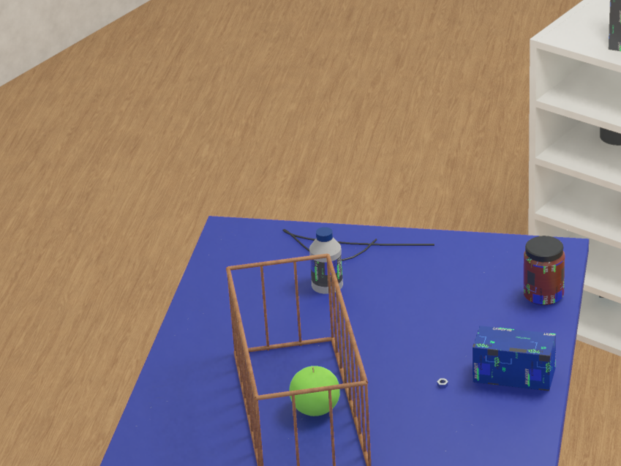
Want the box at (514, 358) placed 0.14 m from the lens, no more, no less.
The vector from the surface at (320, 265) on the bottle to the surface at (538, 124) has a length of 1.37 m.
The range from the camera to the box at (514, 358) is 3.31 m.
